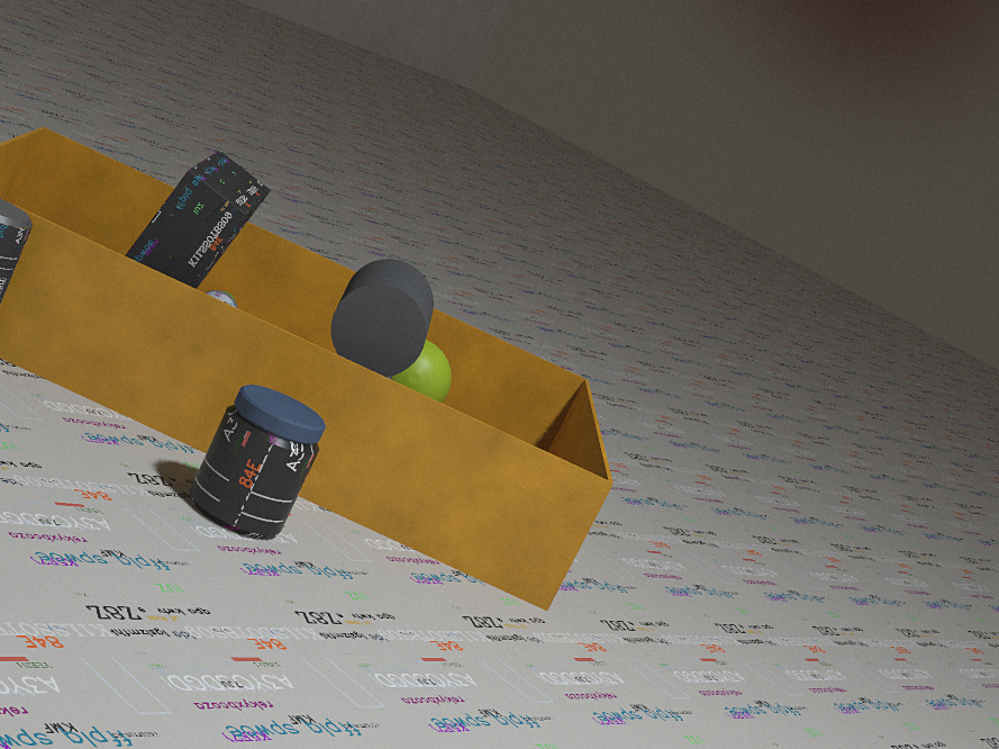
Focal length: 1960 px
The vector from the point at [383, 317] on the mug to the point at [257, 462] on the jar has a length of 0.8 ft.
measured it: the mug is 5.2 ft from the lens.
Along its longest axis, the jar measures 0.4 ft.
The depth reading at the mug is 5.2 ft.
